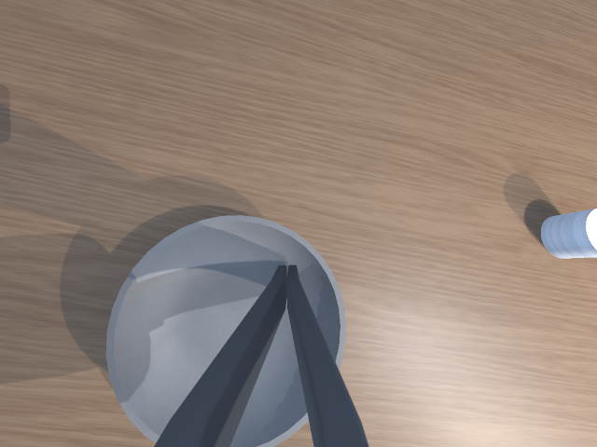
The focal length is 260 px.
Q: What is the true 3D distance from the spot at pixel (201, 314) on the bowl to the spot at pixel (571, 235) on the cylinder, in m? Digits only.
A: 0.235
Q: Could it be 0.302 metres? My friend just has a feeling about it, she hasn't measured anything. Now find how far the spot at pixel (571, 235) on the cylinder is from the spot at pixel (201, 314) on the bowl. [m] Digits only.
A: 0.235
